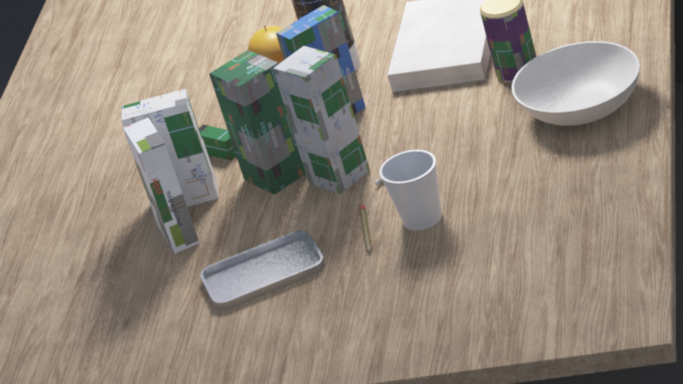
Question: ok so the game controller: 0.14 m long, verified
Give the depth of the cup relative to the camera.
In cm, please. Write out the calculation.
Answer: Physical size ≈ 10.9 cm
Opposite edges: (401, 153), (434, 224)
Size in pixels = √((434 − 401)² + (224 − 153)²) = 78 px
Focal length ≈ 2300 px
Depth = focal length × physical size / size in pixels = 2300 × 10.9 / 78 = 321.4 cm
